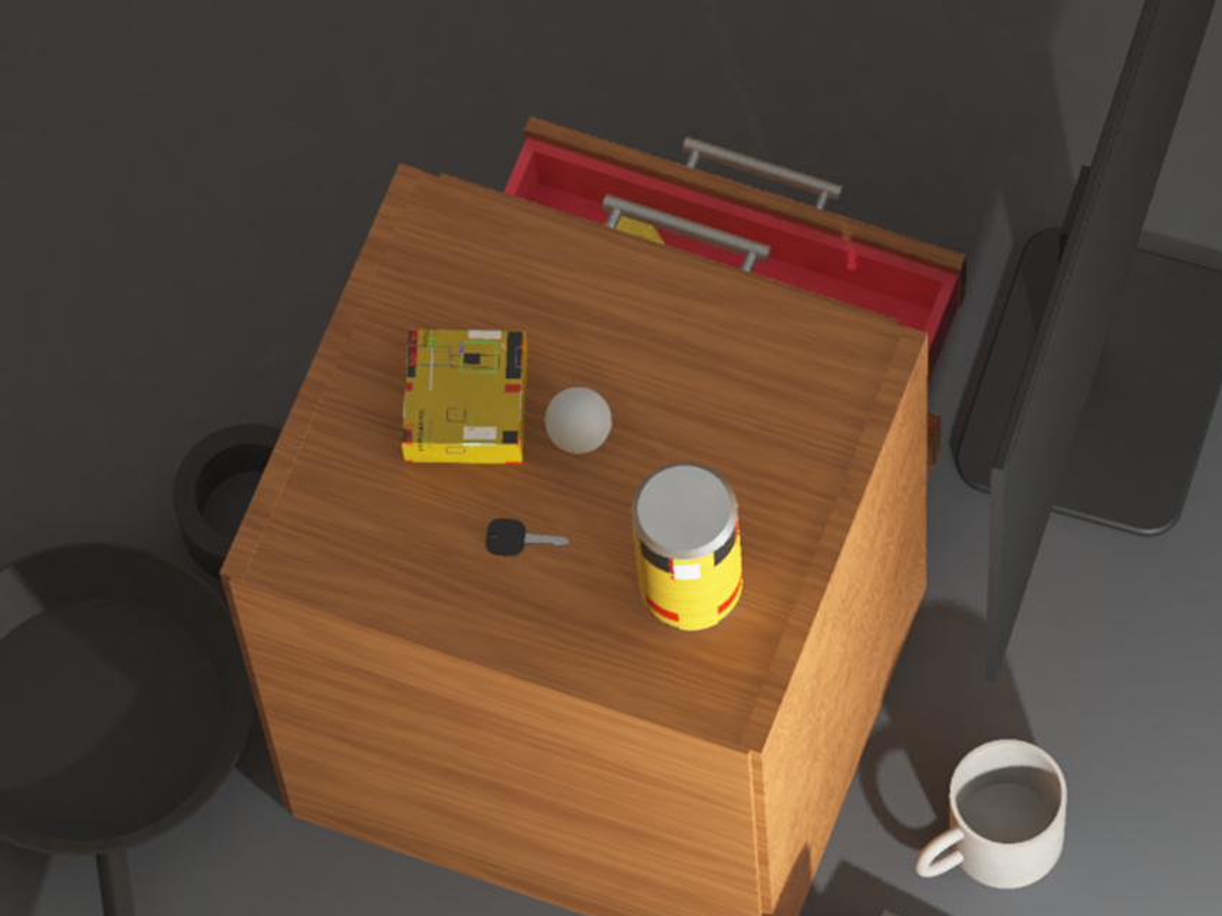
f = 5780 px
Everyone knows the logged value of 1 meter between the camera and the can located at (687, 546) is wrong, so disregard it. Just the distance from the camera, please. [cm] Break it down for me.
Real size ≈ 6.4 cm
Edge pixels: (635, 549), (738, 542)
Size in pixels = sqrt((738 - 635)^2 + (549 - 542)^2) = 103 px
Distance = focal length * real size / size in pixels = 5780 * 6.4 / 103 = 359.1 cm
